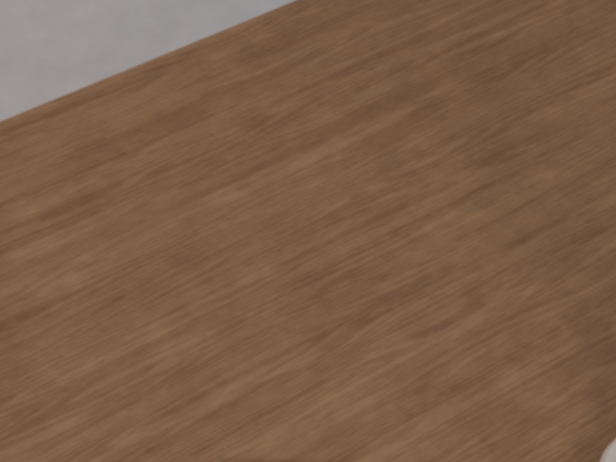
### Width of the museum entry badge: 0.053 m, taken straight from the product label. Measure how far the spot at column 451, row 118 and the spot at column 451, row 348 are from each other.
approx. 0.36 m

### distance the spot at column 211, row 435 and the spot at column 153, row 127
approx. 0.45 m

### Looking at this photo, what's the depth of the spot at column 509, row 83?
approx. 1.99 m

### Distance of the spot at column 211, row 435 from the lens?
approx. 1.55 m

